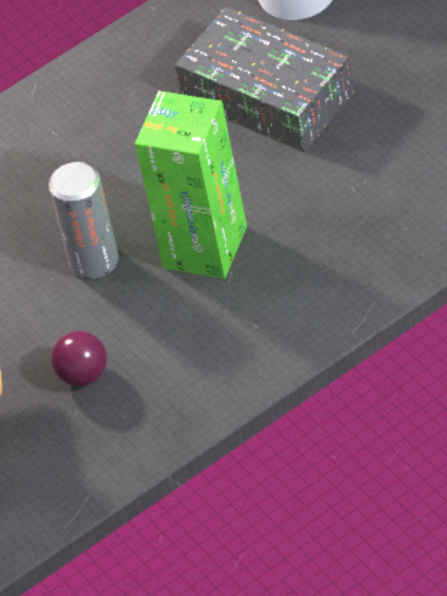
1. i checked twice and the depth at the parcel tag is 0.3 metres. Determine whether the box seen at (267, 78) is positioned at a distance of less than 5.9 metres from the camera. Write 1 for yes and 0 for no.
1
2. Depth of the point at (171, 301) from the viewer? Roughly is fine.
3.9 metres.
